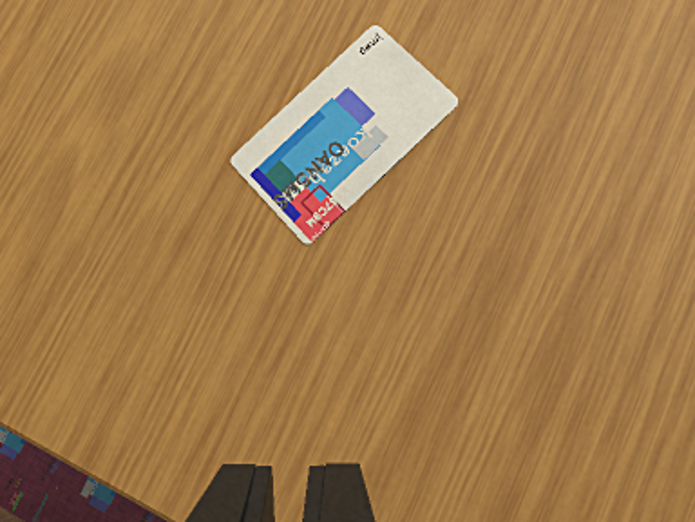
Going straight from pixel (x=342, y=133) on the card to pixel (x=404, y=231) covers 5 centimeters.
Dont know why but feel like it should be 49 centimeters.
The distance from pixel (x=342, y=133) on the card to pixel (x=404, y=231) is 5 centimeters.
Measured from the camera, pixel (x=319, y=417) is 33 centimeters away.
